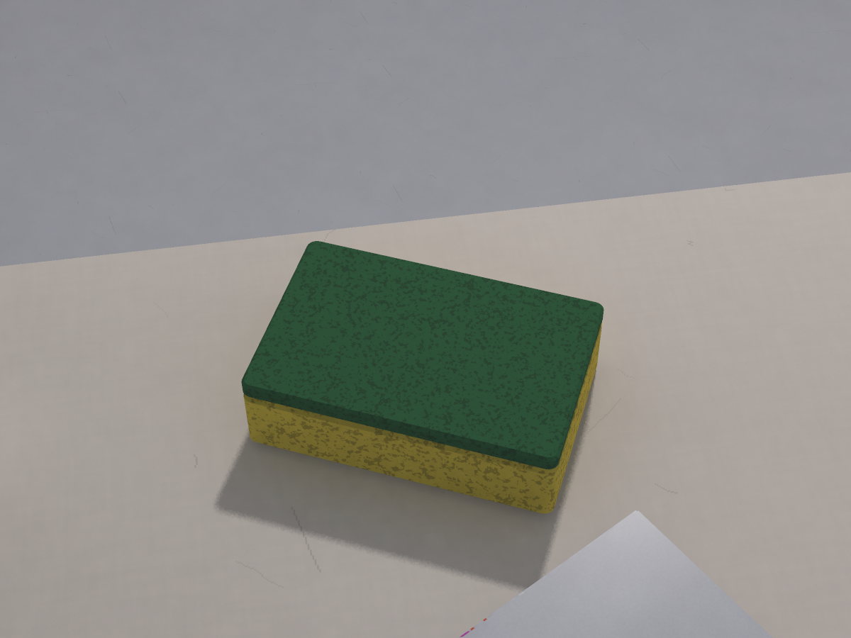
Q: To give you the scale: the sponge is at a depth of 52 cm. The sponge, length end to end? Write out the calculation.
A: Depth: about 52.0 cm (your figure)
Edges: (264, 332), (582, 411)
Size in the image = sqrt((582 - 264)^2 + (411 - 332)^2) = 328 px
Focal length: about 1550 px
Real size = depth * size in the image / focal length = 52.0 * 328 / 1550 = 11.0 cm
